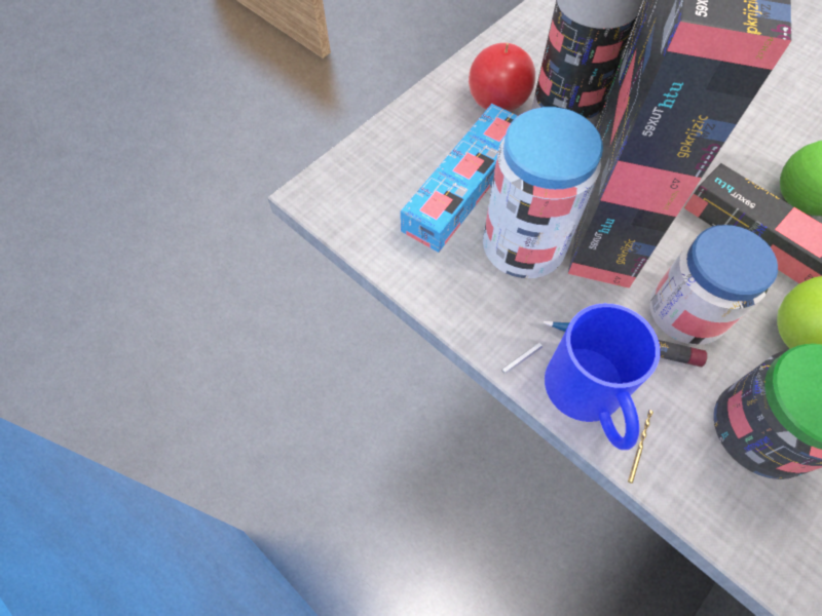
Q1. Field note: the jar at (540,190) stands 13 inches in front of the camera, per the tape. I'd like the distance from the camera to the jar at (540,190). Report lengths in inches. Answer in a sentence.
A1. The depth is 13 inches.

